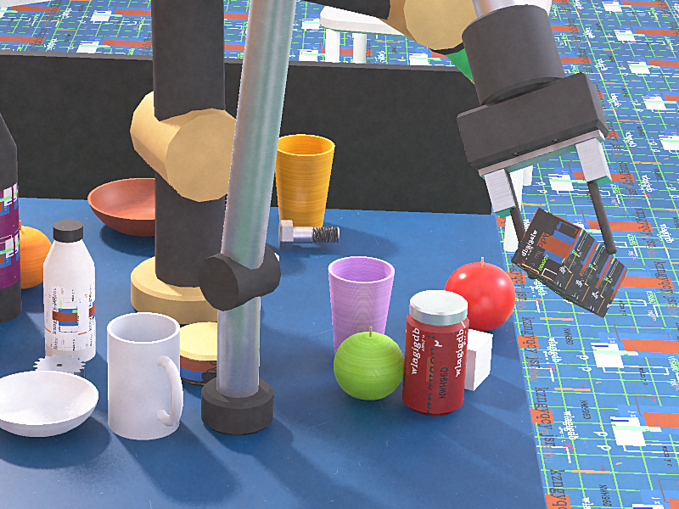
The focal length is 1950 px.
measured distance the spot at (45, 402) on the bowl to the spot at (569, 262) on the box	63 cm
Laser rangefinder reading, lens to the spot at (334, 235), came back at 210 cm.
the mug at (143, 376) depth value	168 cm
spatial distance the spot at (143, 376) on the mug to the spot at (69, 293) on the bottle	16 cm
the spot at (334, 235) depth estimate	210 cm
